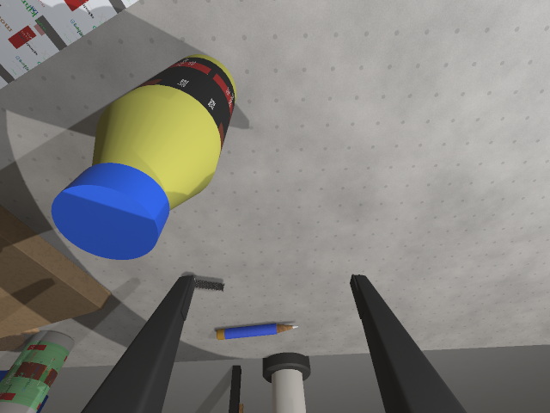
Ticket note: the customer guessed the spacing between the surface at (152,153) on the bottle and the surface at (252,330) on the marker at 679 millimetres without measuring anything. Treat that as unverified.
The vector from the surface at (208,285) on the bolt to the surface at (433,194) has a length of 284 millimetres.
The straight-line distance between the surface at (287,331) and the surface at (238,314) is 94 millimetres.
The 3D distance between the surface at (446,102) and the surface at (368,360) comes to 2542 millimetres.
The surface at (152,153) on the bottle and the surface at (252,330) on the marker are 382 millimetres apart.
